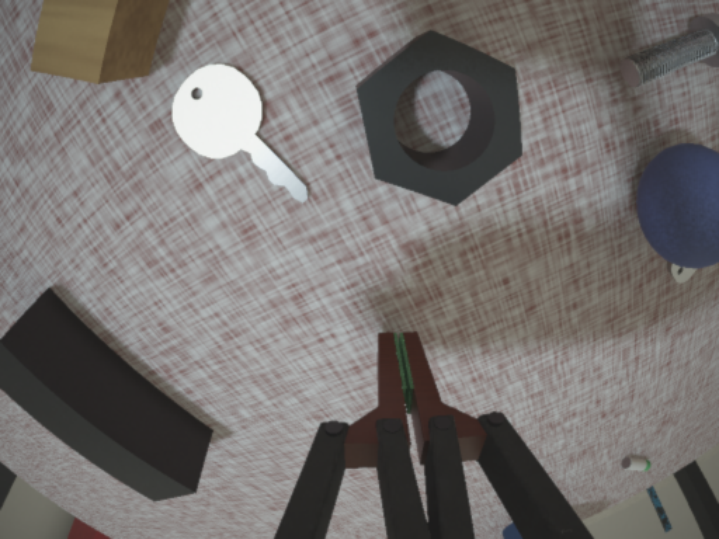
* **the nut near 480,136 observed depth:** 90 mm.
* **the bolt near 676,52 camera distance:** 72 mm.
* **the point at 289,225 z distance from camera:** 117 mm.
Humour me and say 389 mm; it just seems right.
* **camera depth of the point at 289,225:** 117 mm.
